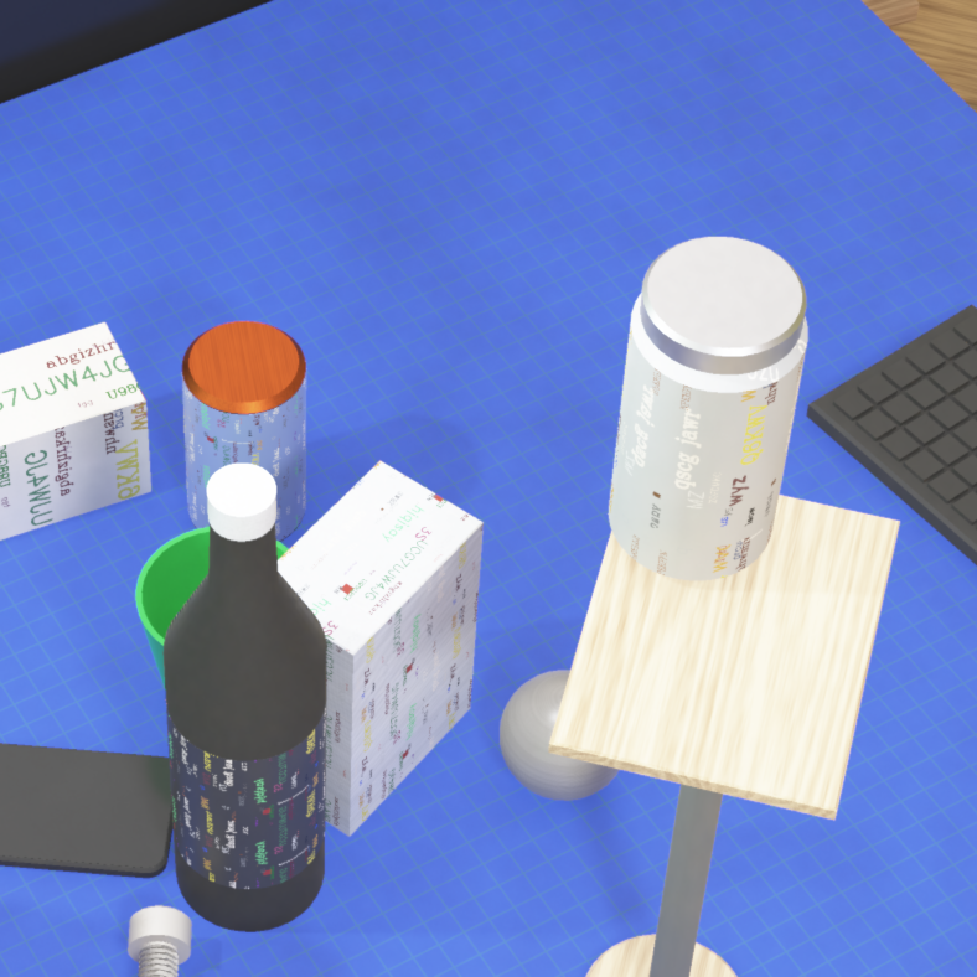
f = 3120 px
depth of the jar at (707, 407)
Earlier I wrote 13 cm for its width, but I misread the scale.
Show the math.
Real span ≈ 6.8 cm
Edge pixels: (621, 398), (792, 419)
Apparent span = √((792 − 621)² + (419 − 398)²) = 172 px
Distance = focal length × real span ÷ apparent span = 3120 × 6.8 ÷ 172 = 123.3 cm
